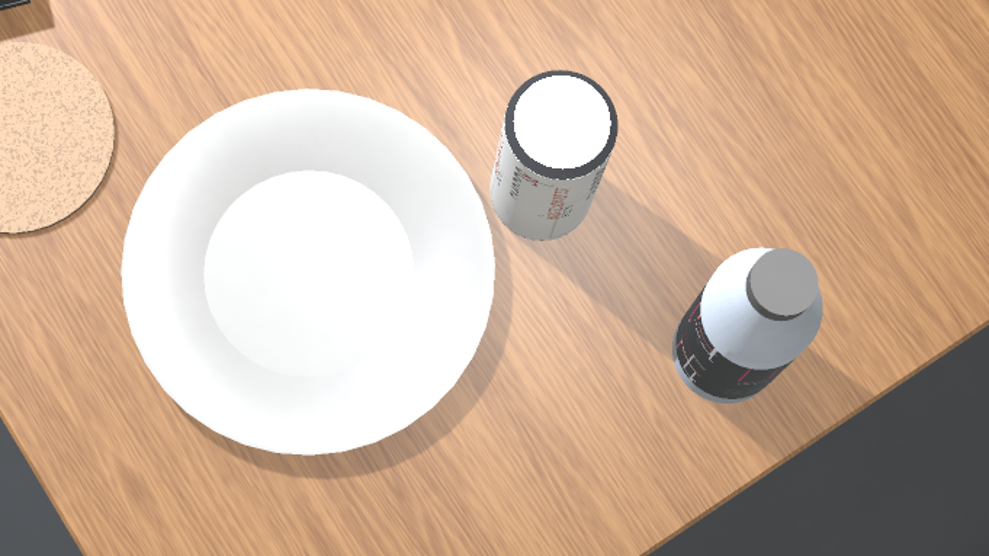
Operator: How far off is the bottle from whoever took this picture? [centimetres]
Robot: Around 101 centimetres.
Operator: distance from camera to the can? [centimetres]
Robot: Around 103.8 centimetres.
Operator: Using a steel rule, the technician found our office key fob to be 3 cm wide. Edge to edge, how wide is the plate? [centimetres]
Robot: Around 18.8 centimetres.
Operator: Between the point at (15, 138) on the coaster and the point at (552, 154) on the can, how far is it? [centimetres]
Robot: Around 30.2 centimetres.
